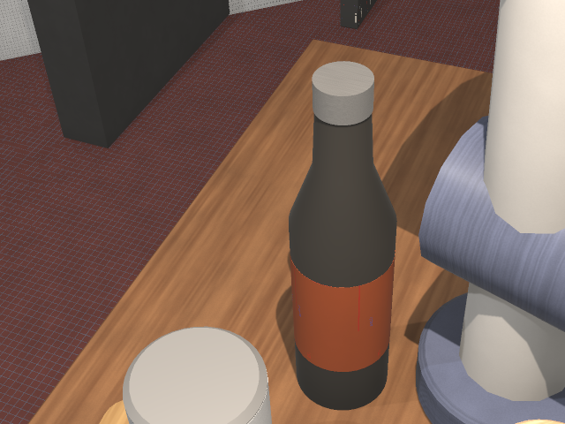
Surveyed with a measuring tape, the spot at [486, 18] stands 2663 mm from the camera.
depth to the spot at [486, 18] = 2663 mm
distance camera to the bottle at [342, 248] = 459 mm
